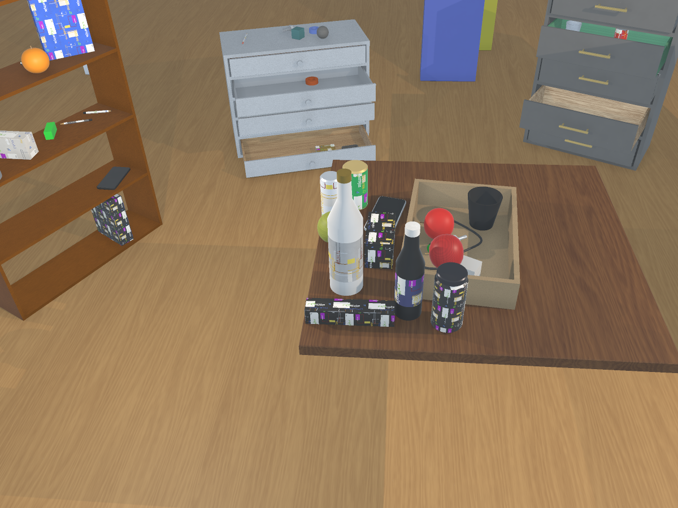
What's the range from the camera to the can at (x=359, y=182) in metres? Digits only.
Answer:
1.62
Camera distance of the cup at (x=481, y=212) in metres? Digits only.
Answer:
1.55
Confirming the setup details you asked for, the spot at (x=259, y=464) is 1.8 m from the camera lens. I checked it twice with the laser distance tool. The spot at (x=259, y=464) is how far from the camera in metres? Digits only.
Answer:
1.8
